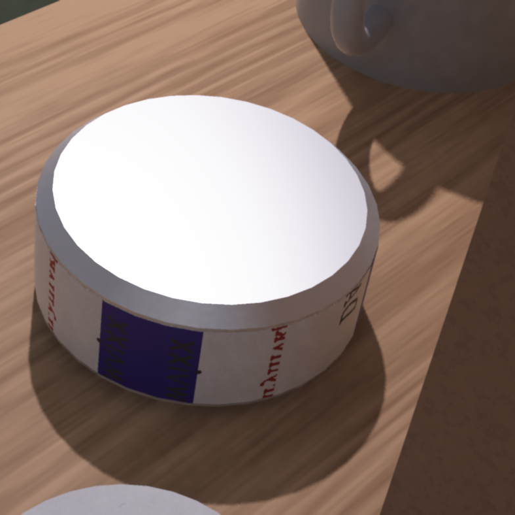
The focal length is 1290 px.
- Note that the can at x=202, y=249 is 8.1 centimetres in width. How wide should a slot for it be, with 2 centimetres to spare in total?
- 10.1 centimetres
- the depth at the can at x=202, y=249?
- 29.9 centimetres
